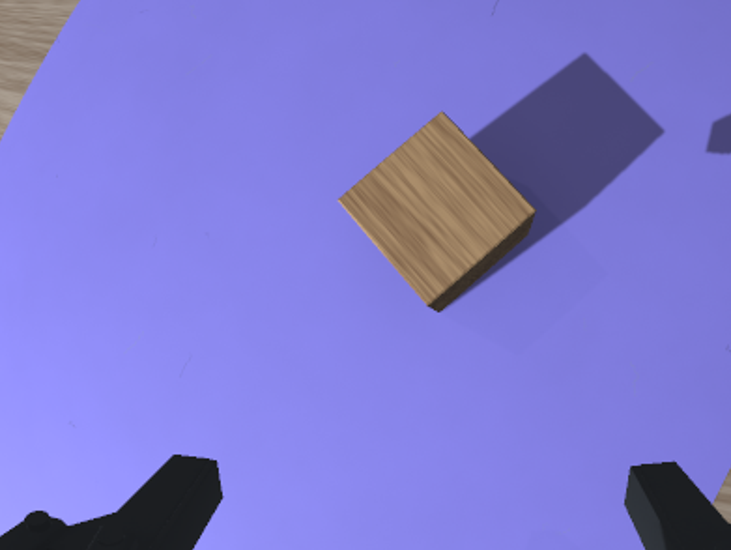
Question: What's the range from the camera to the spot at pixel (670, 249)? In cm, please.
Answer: ~21 cm

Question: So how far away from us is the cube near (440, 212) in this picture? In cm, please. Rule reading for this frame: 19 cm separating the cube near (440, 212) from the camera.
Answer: 19 cm

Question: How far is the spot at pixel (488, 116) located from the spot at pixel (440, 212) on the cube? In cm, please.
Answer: ~7 cm

